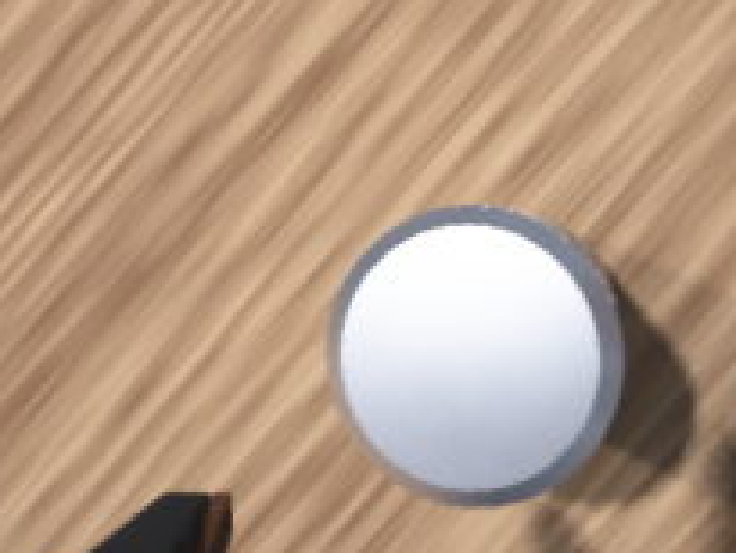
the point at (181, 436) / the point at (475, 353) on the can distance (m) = 0.18
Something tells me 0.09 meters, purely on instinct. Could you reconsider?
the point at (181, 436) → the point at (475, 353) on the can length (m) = 0.18
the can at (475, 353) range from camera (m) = 0.173
